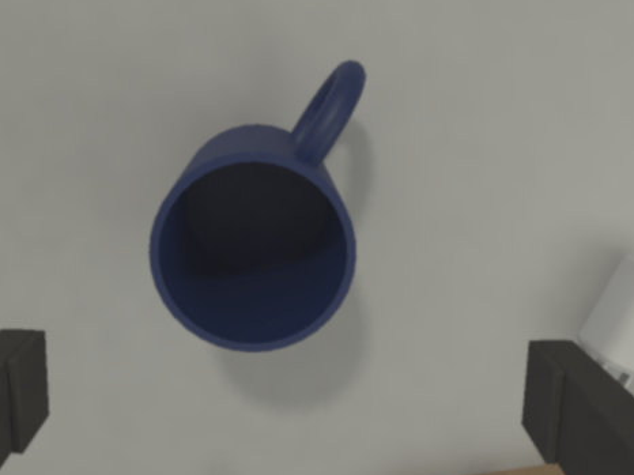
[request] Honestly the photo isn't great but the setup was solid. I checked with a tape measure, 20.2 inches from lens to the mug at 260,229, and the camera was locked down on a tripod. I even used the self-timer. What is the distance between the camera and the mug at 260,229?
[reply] 20.2 inches
